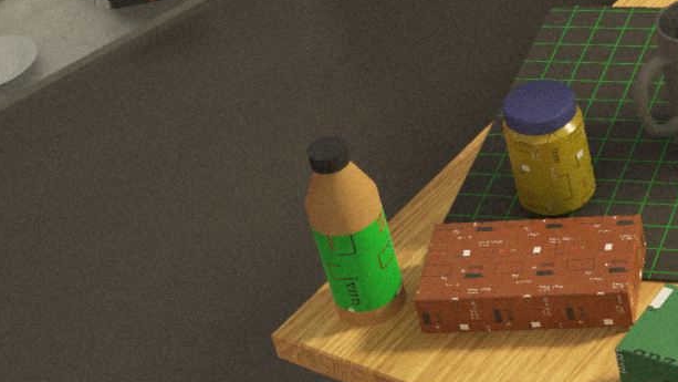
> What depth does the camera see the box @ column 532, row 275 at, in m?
1.54m
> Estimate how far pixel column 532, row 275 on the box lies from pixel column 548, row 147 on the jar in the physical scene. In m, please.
0.11m
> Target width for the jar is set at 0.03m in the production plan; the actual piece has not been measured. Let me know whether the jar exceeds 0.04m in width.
yes
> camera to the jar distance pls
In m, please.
1.6m
